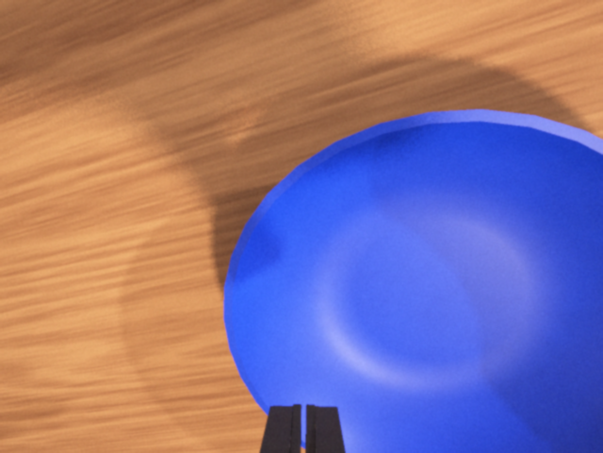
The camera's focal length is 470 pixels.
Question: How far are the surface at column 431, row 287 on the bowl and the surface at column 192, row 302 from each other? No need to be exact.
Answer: approximately 10 cm

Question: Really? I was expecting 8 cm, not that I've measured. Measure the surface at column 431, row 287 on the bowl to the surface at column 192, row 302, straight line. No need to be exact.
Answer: approximately 10 cm

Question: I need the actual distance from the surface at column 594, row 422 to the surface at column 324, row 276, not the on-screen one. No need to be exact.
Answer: approximately 11 cm

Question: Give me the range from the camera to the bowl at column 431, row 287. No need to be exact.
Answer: approximately 18 cm

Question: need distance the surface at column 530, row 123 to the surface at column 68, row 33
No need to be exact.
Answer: approximately 15 cm

